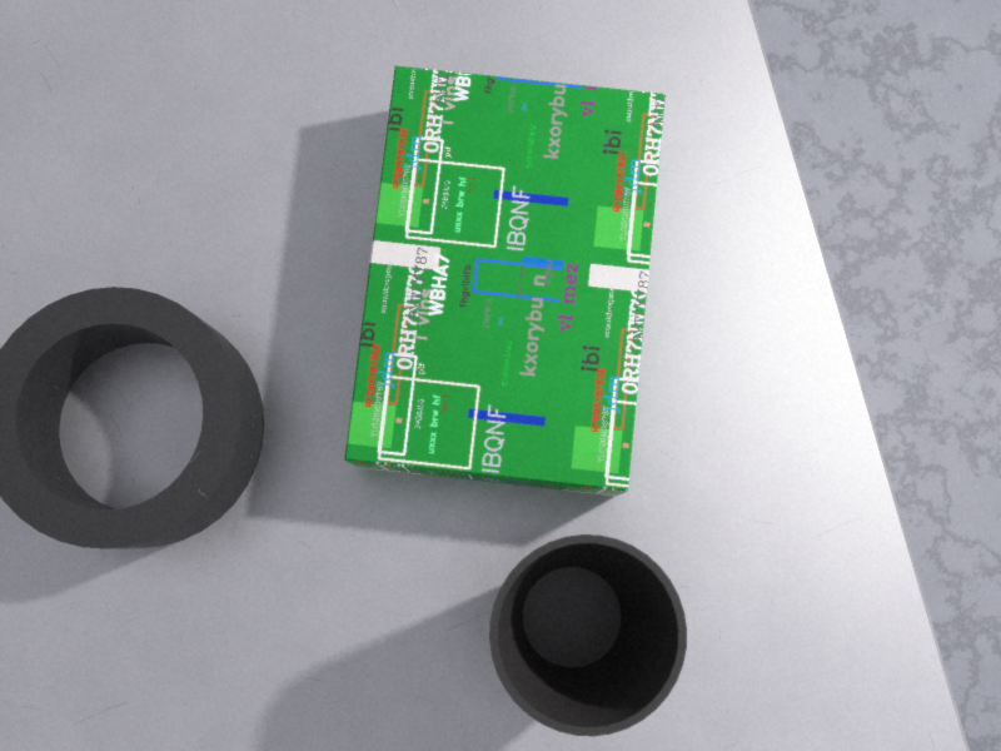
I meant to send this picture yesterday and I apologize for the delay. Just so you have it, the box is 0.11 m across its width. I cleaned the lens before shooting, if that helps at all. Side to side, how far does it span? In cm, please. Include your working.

Physical size = 11.0 cm, as given
Answer: 11.0 cm
